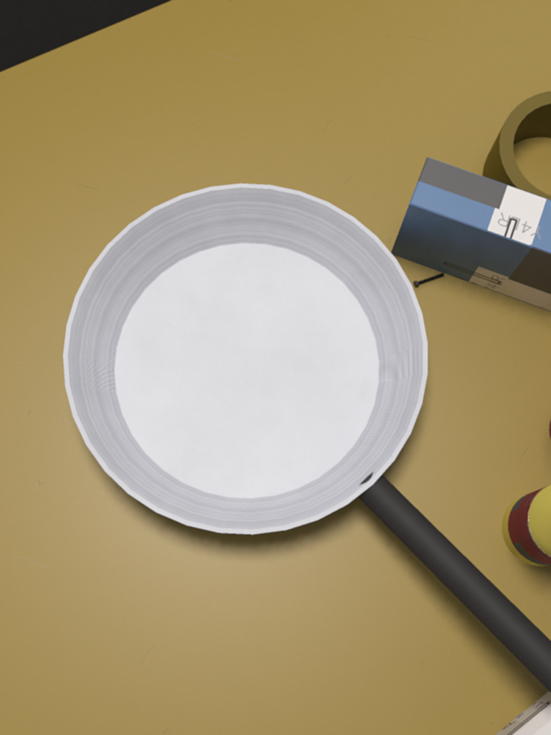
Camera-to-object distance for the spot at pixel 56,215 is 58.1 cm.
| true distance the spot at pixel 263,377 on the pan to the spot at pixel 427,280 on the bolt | 12.8 cm |
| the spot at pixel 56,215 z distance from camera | 58.1 cm |
